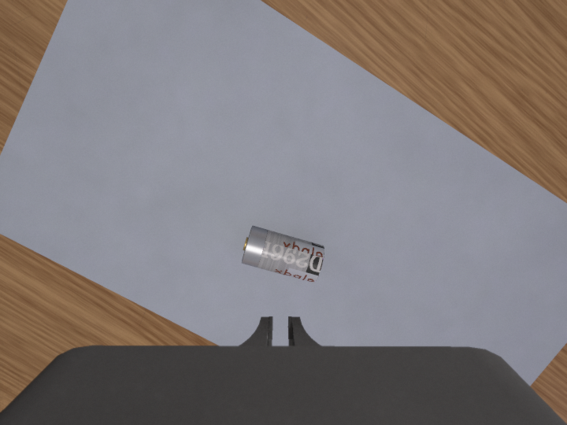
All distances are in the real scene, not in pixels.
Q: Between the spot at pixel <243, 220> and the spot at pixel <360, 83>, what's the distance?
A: 4.7 in
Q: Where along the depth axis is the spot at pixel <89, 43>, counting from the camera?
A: 8.9 in
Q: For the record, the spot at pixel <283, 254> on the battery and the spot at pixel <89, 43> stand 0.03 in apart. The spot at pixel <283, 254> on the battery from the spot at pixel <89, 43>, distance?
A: About 7 in, going by the photo. Is 0.03 in a typo?
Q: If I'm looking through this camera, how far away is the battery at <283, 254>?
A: 9.1 in
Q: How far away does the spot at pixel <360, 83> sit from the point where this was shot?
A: 9.2 in
